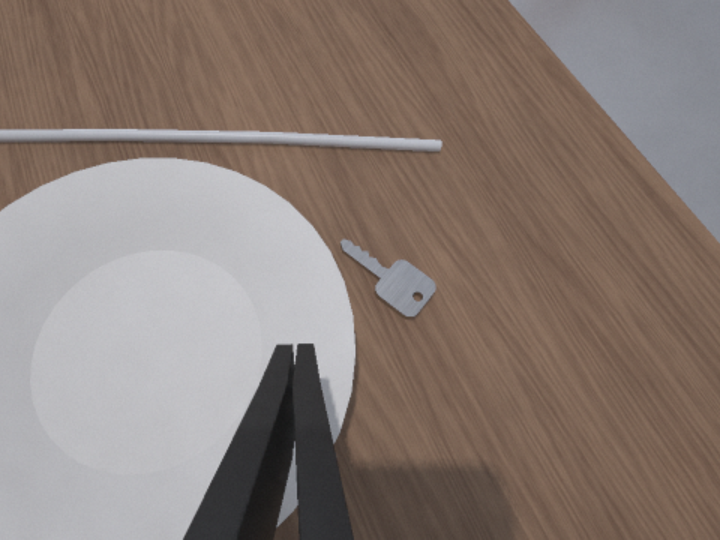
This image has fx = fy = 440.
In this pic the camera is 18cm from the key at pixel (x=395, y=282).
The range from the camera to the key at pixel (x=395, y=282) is 18cm.
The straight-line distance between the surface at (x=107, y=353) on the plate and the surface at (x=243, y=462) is 10.3cm.
